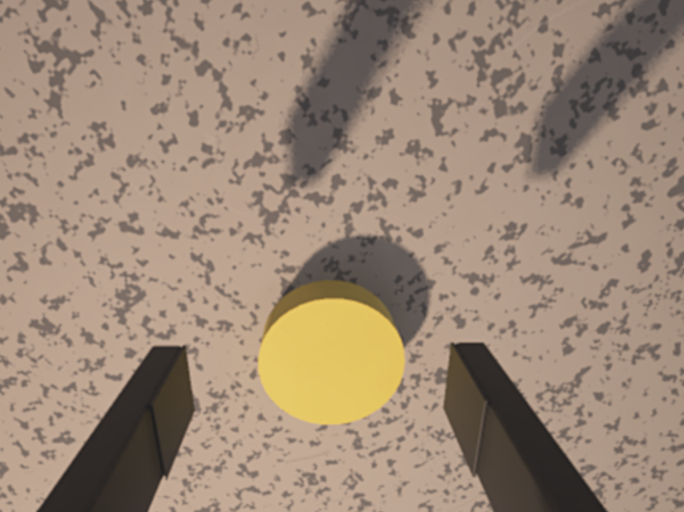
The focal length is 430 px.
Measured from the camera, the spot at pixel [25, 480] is 19.1 cm away.
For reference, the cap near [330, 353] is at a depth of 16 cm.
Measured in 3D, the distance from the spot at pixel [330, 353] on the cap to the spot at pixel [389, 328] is 2.4 cm.
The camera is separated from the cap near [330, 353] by 16 cm.
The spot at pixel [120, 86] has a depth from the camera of 14.3 cm.
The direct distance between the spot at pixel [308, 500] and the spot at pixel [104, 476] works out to 16.3 cm.
